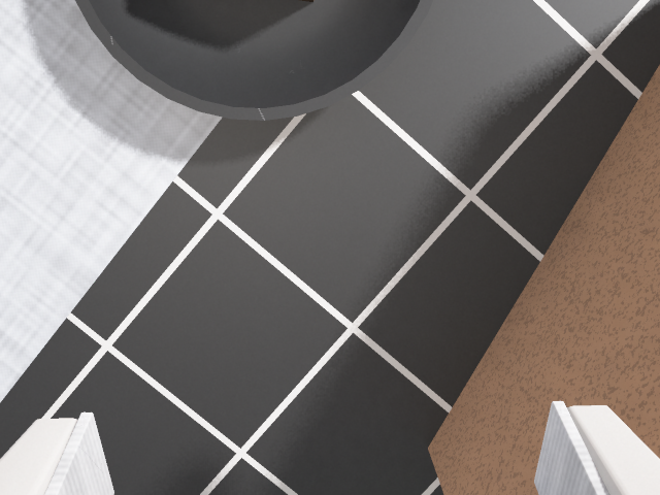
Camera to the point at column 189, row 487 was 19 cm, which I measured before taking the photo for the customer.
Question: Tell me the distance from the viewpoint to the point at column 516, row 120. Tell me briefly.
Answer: The depth is 17.5 cm.

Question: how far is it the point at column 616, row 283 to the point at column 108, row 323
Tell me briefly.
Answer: I get 13.8 cm.

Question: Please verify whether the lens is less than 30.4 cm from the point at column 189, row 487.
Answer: Yes

